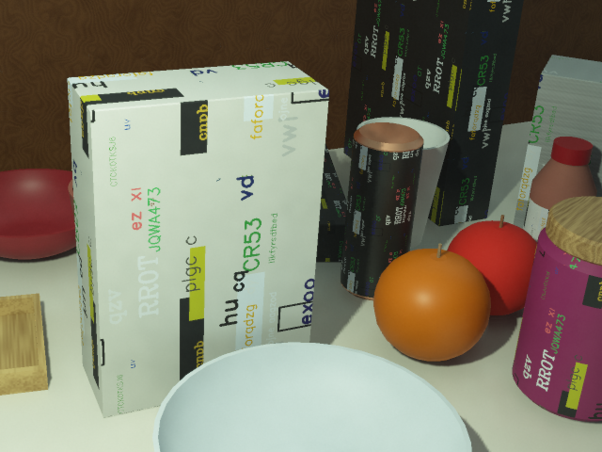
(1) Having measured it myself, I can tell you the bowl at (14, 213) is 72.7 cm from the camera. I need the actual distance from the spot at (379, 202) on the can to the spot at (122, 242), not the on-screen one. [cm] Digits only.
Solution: 20.4
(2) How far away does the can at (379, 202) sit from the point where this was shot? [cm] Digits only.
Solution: 61.7
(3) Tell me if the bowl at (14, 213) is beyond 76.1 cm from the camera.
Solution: no
